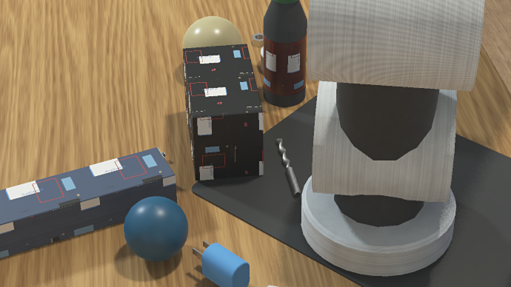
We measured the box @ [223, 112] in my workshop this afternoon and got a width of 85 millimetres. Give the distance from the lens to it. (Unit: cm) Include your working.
True span ≈ 8.5 cm (from the question)
Edges: (187, 114), (261, 108)
Span in pixels = √((261 − 187)² + (114 − 108)²) = 74 px
Focal length ≈ 1070 px
Distance = focal length × true span / span in pixels = 1070 × 8.5 / 74 = 122.9 cm
